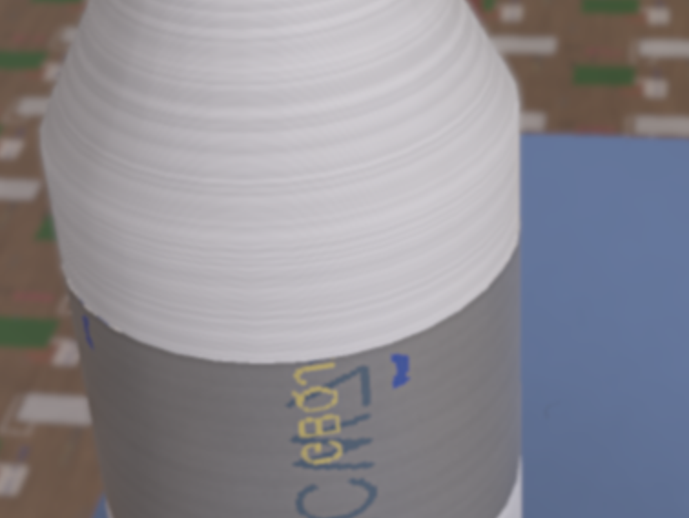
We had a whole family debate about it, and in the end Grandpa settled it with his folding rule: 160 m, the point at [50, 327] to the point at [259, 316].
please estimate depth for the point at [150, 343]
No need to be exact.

22 centimetres.

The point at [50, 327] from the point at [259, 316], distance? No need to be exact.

About 156 centimetres, going by the photo. Is 160 m a typo?

